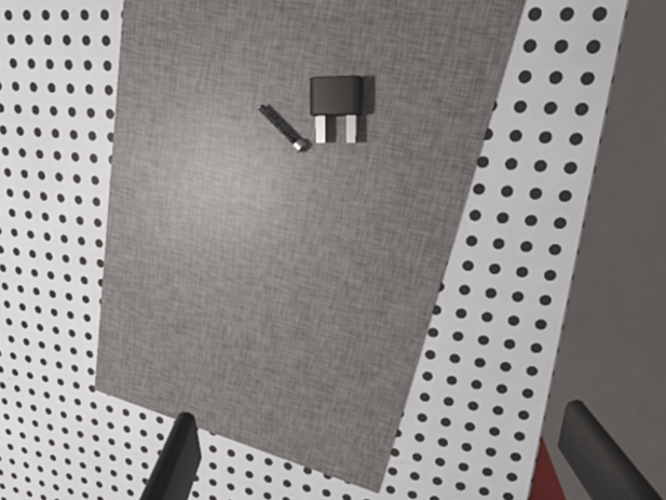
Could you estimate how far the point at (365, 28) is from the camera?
29.5 centimetres.

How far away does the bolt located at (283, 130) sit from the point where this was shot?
31.5 centimetres.

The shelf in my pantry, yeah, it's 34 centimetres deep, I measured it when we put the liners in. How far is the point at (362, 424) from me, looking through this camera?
35.8 centimetres.

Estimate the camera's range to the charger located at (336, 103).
29.3 centimetres.

